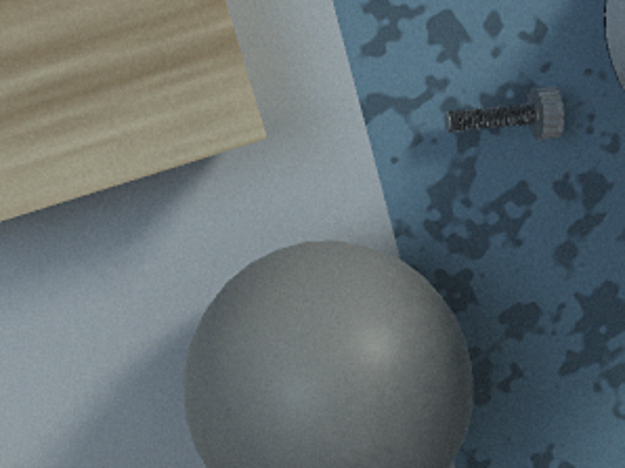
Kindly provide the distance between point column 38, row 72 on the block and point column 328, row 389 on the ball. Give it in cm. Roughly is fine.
6 cm
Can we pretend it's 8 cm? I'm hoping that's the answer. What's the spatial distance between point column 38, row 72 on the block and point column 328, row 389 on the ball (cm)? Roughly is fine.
6 cm
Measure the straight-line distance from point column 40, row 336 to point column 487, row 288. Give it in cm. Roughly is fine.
8 cm
